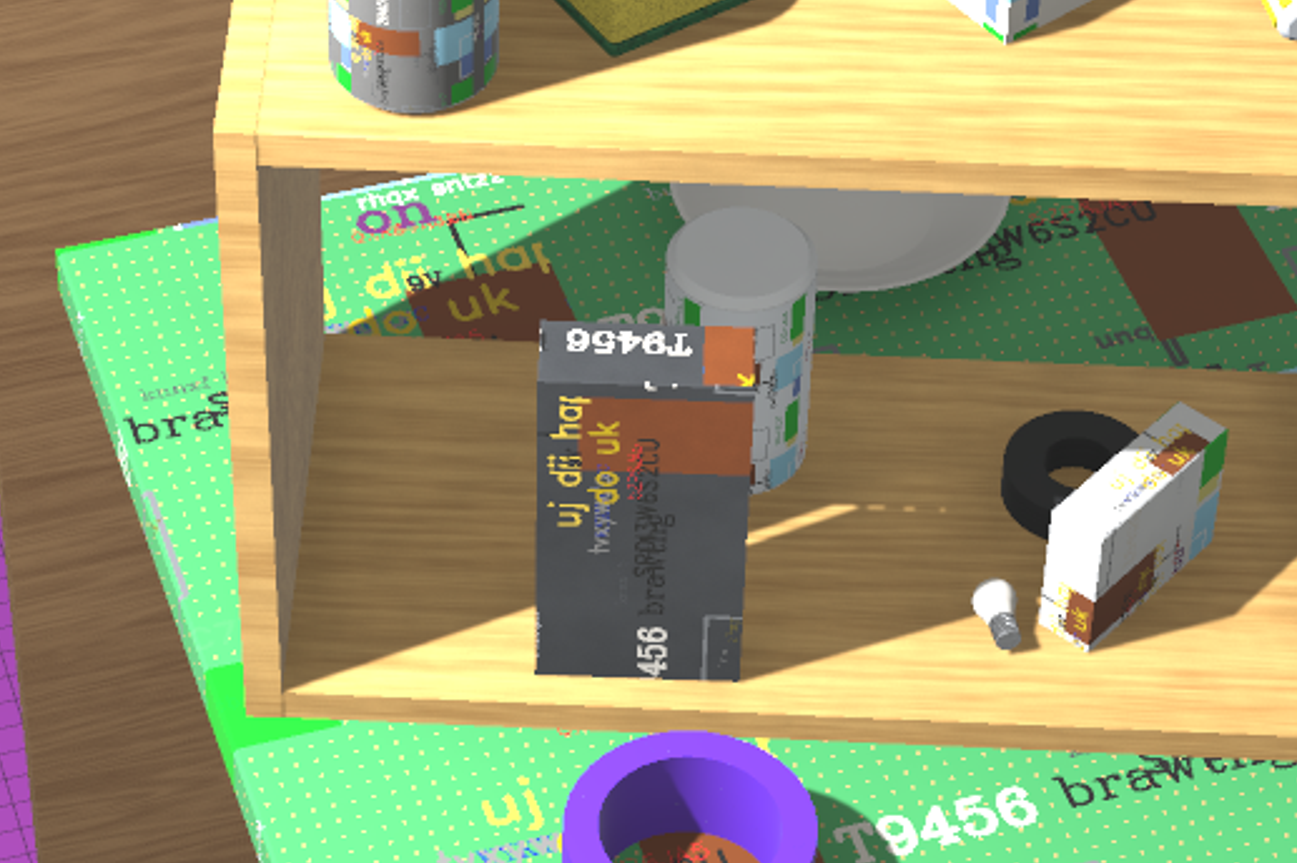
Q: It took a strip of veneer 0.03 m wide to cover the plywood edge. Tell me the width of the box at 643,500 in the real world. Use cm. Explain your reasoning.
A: Distance from the camera ≈ 199.2 cm
Edge pixels: (538, 497), (746, 504)
Size in pixels = √((746 - 538)² + (504 - 497)²) = 208 px
Focal length ≈ 4800 px
True size = distance from the camera × size in pixels / focal length = 199.2 × 208 / 4800 = 8.6 cm
